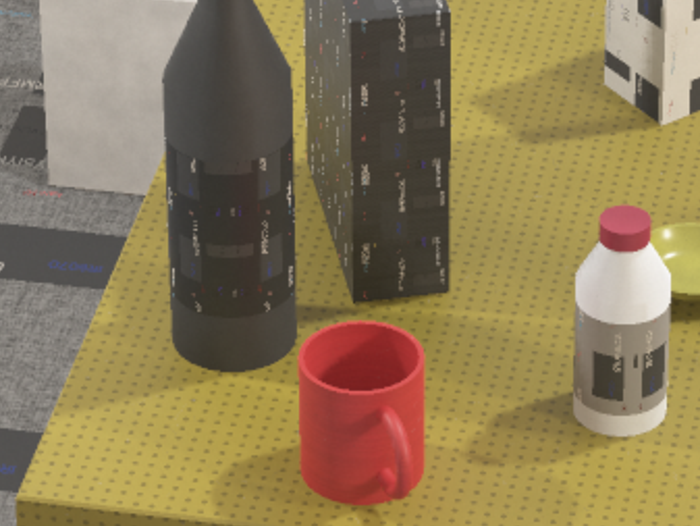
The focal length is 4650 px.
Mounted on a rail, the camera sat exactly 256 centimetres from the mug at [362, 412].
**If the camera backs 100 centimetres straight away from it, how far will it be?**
That would be 356 centimetres.

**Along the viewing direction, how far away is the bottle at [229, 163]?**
The depth is 262 centimetres.

